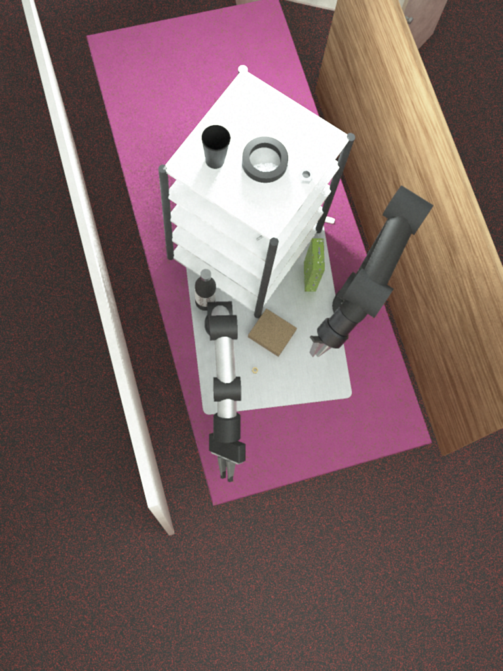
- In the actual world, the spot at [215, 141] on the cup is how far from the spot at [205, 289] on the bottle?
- 0.49 m
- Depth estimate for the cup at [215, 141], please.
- 1.92 m
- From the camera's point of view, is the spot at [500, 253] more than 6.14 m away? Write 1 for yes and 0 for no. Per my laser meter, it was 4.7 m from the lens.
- 0
